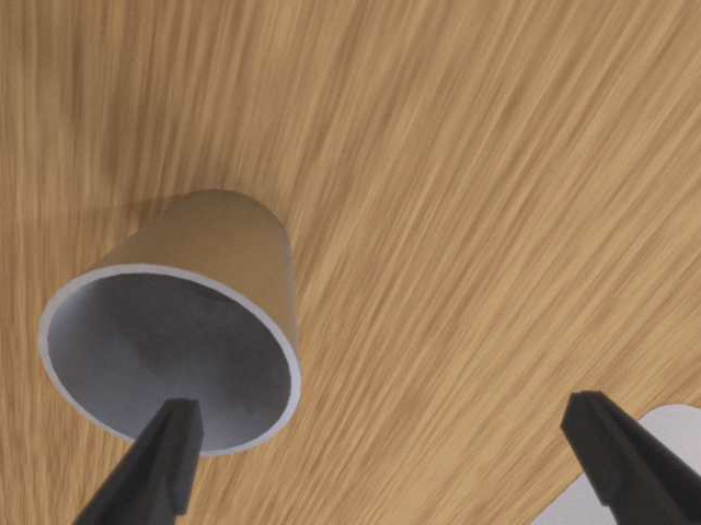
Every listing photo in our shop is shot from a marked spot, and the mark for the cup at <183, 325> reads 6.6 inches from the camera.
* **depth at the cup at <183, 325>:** 6.6 inches
